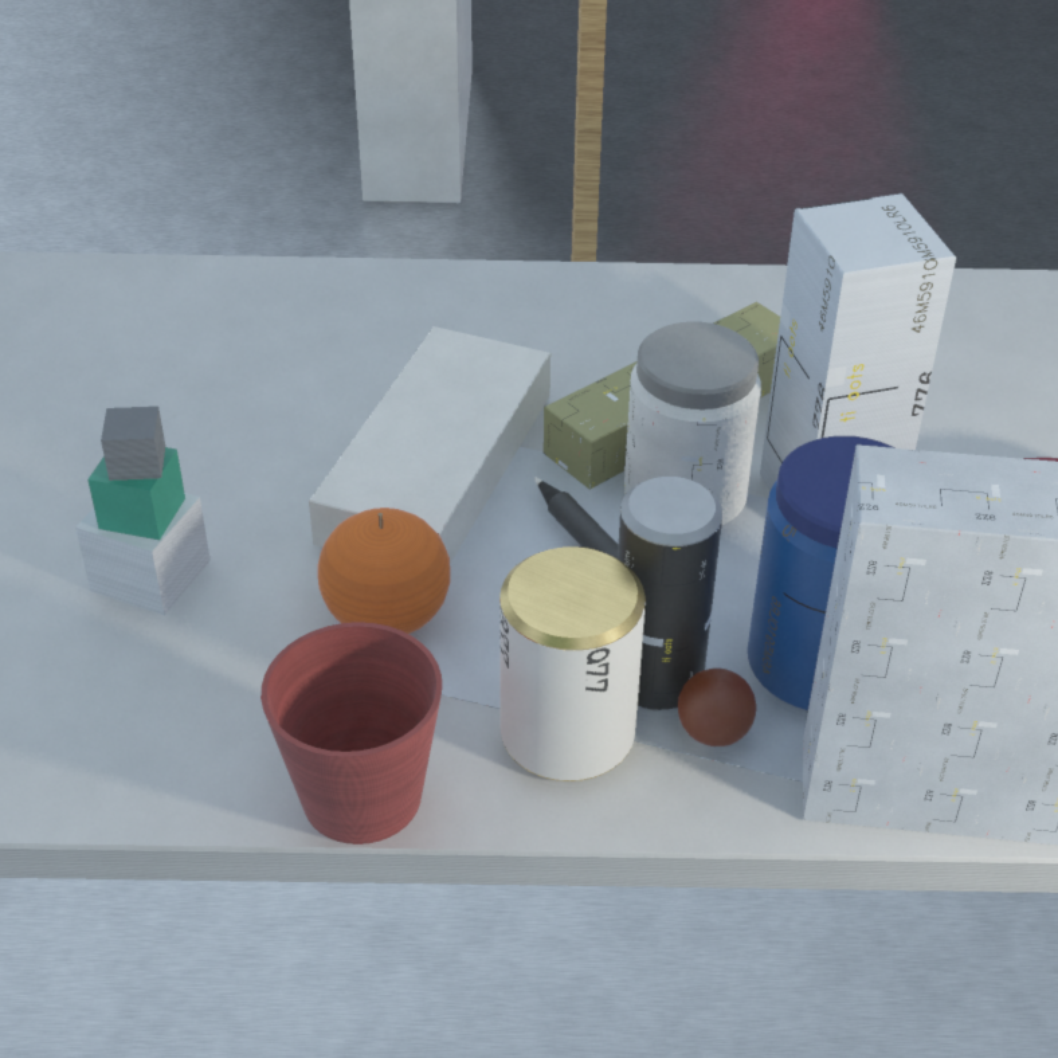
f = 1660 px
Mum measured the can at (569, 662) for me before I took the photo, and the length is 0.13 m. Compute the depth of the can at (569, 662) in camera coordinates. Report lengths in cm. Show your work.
True span ≈ 13.0 cm (given)
Edge pixels: (571, 547), (571, 780)
Apparent span = 780 - 547 = 233 px
Depth = focal length · true span / apparent span = 1660 · 13.0 / 233 = 92.6 cm
